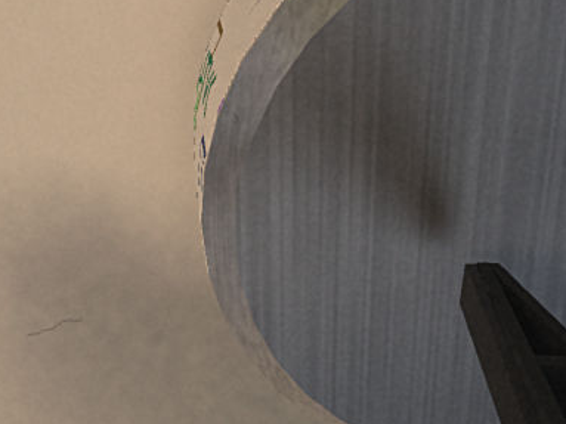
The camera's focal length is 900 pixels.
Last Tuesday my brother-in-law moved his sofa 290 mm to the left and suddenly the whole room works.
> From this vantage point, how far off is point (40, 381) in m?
0.159
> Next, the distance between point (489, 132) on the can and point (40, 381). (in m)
0.093
